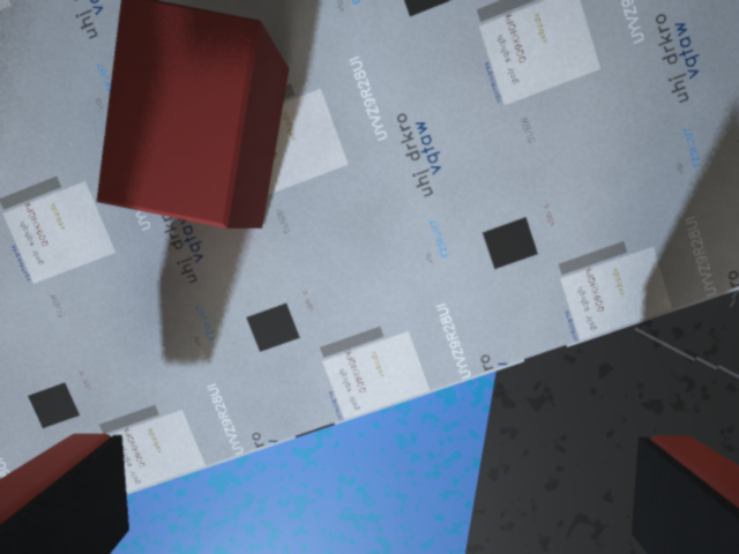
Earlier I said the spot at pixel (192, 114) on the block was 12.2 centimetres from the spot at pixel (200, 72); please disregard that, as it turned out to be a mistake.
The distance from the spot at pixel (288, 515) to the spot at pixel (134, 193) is 9.1 centimetres.
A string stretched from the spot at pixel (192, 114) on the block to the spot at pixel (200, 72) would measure 0.7 centimetres.
